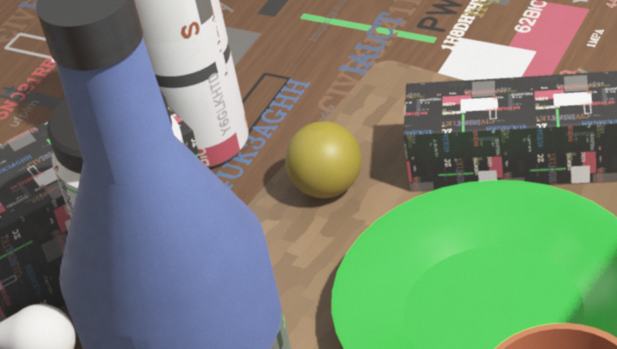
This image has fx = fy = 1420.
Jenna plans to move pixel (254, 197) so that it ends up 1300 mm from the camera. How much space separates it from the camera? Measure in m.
Estimated at 0.809 metres.
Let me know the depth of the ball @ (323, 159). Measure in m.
Looks like 0.771 metres.
